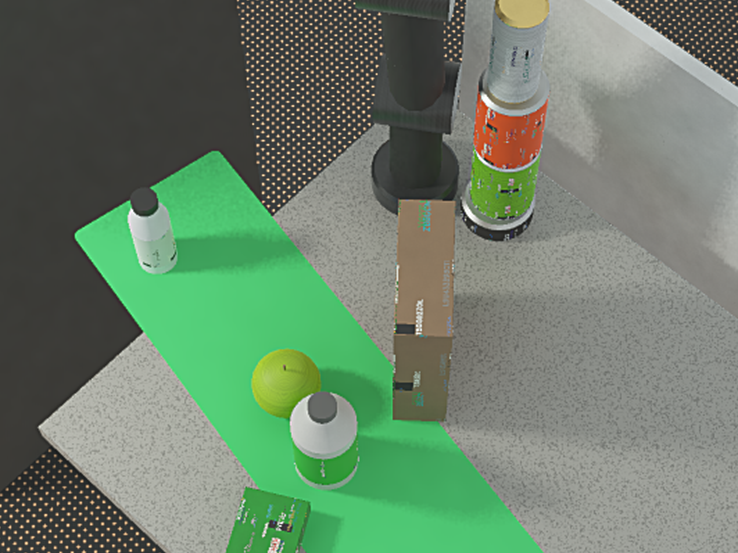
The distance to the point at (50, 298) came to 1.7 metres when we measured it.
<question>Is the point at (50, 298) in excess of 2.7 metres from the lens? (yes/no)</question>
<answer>No</answer>
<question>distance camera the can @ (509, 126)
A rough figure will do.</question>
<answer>The camera is 1.2 metres from the can @ (509, 126).</answer>
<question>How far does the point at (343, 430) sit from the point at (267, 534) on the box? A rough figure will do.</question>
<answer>Straight line: 0.1 metres.</answer>
